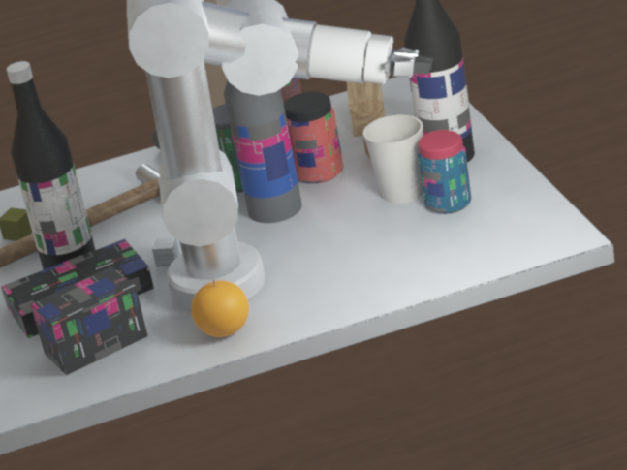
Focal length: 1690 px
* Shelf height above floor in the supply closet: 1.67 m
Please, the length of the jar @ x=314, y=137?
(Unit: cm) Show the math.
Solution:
Distance from the camera ~ 235.8 cm
Opposite edges: (306, 92), (322, 181)
Apparent span = sqrt((322 - 306)**2 + (181 - 92)**2) = 90 px
Real span = distance from the camera * apparent span / focal length = 235.8 * 90 / 1690 = 12.6 cm
